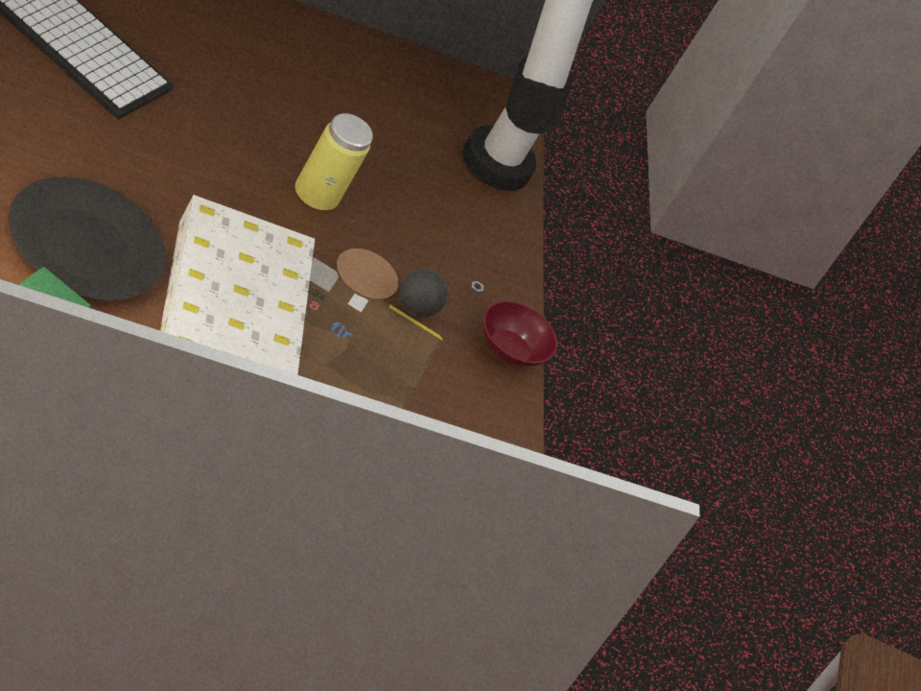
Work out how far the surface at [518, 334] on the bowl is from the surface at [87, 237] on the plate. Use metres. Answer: 0.68 m
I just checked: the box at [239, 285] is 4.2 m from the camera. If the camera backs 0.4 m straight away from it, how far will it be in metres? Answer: 4.6 m
